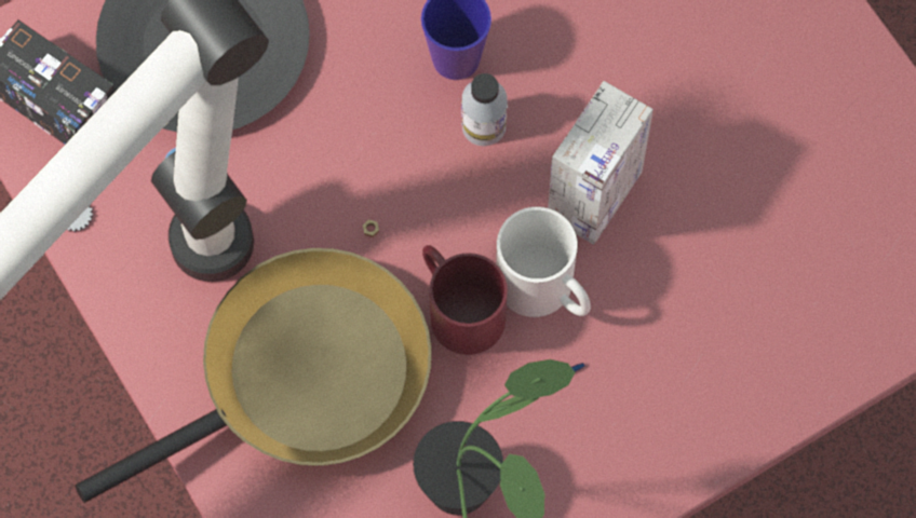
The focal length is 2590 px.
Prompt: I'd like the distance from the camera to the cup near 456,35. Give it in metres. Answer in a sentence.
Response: The depth of the cup near 456,35 is 2.89 metres.

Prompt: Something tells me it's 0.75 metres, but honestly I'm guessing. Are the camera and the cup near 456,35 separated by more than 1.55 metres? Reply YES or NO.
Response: YES

